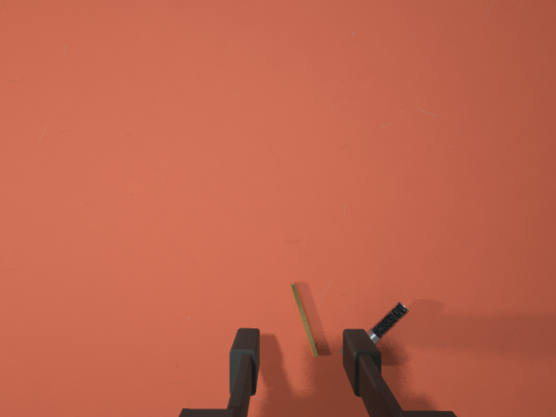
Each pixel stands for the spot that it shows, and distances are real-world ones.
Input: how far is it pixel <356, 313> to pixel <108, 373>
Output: The distance is about 6.1 inches.
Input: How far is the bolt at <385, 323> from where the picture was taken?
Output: About 7.2 inches.
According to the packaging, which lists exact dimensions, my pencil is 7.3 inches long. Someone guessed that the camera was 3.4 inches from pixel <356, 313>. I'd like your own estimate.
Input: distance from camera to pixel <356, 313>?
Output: Roughly 7.6 inches.
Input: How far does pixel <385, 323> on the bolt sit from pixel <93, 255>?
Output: Approximately 7 inches.
